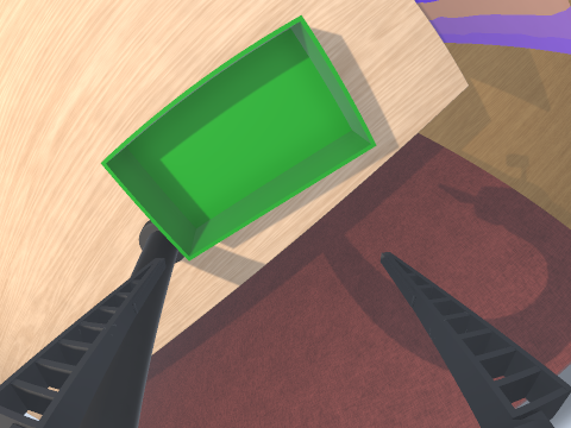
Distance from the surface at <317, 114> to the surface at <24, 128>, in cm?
about 50.2 centimeters

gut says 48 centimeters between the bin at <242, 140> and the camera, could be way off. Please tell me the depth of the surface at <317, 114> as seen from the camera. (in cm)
about 45.9 centimeters

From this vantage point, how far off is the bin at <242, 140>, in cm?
about 46.4 centimeters

